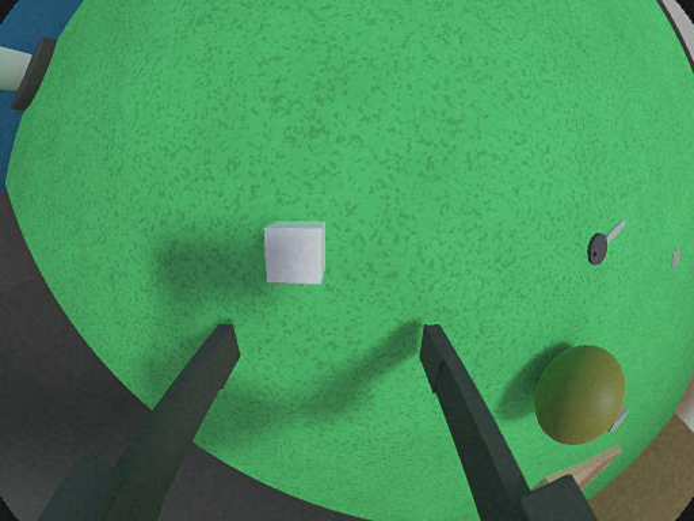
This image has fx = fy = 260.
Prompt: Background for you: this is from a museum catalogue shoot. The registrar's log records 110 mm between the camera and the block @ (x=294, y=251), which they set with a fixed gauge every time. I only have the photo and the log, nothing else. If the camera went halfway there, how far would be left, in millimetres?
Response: 55 mm

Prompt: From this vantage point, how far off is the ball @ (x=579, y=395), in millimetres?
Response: ~104 mm

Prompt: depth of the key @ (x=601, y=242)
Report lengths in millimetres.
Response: ~129 mm

